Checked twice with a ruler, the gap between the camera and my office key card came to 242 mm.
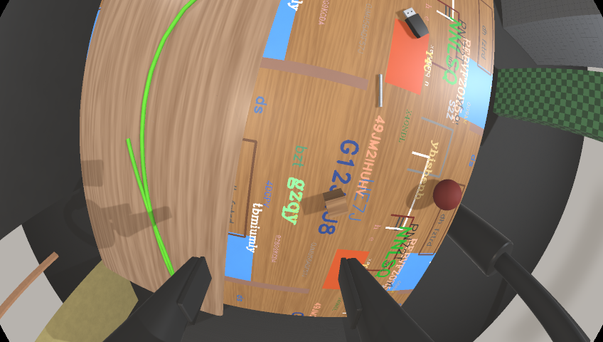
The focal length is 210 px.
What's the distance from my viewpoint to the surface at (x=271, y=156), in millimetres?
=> 210 mm.
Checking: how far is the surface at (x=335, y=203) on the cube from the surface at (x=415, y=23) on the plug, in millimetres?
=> 212 mm.
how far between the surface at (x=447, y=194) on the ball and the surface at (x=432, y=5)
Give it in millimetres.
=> 225 mm.
